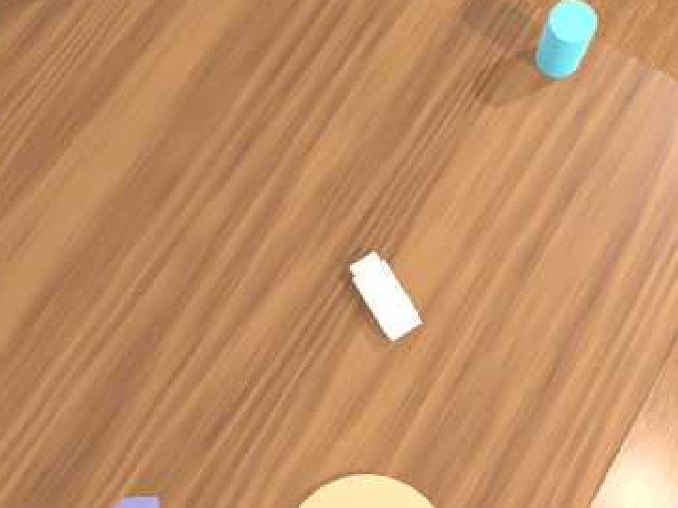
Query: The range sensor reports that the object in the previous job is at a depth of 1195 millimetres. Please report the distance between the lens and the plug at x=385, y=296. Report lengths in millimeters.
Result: Somewhere near 390 millimetres.
